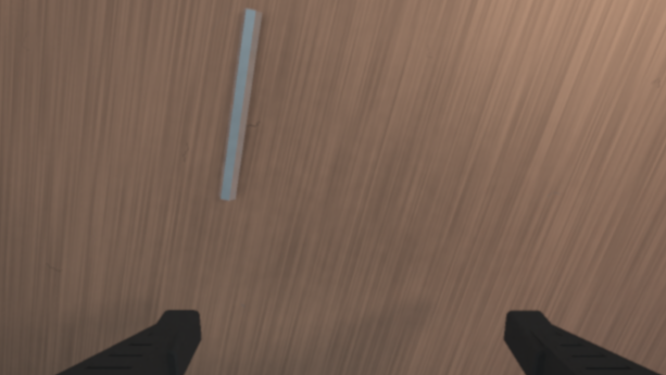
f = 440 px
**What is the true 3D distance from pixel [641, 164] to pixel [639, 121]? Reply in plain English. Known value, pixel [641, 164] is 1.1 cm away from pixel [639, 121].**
You said it's 1.1 cm.

